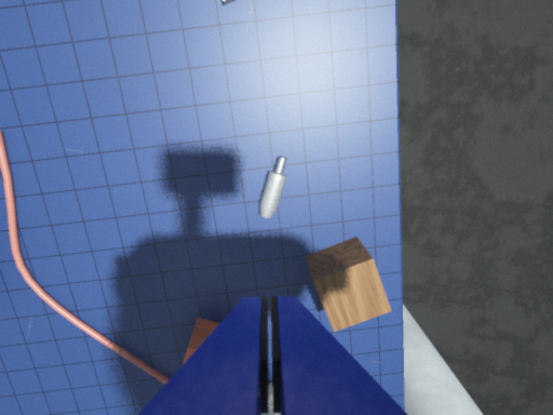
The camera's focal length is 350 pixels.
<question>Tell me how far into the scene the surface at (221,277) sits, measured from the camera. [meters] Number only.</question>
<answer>0.247</answer>
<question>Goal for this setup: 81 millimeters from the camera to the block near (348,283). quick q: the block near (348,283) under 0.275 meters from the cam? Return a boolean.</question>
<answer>true</answer>
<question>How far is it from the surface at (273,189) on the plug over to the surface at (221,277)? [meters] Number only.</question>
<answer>0.076</answer>
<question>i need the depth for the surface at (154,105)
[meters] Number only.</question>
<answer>0.215</answer>
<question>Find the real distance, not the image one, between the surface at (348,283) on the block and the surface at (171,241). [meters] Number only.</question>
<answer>0.121</answer>
